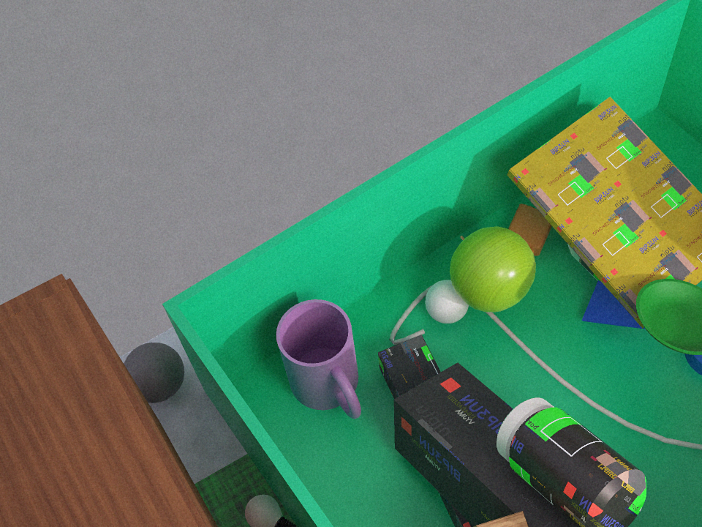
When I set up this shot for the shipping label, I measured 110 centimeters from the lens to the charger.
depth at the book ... 97.5 centimeters
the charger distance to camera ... 110 centimeters
